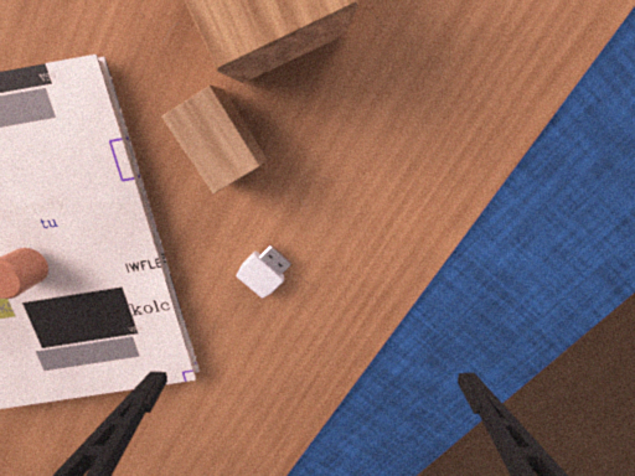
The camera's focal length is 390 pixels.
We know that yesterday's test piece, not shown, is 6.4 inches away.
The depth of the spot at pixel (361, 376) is 10.4 inches.
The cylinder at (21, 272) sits 8.1 inches from the camera.
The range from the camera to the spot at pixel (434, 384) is 10.6 inches.
